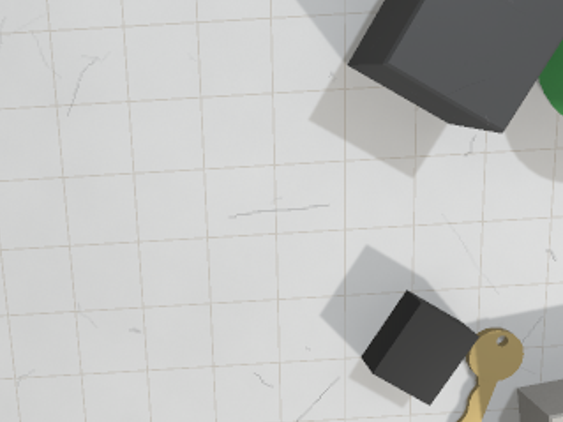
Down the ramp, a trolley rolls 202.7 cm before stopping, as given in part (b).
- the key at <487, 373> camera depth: 26.4 cm.
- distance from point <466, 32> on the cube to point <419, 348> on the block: 10.3 cm.
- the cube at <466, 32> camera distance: 20.2 cm.
